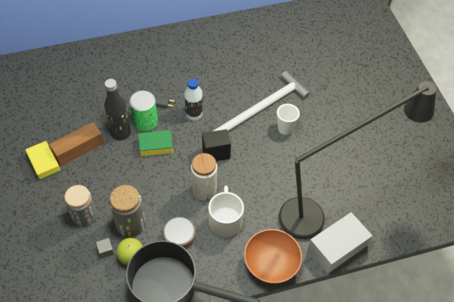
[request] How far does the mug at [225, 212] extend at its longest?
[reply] 0.14 meters.
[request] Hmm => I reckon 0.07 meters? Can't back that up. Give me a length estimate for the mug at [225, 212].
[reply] 0.14 meters.
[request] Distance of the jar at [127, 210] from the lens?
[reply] 1.54 meters.
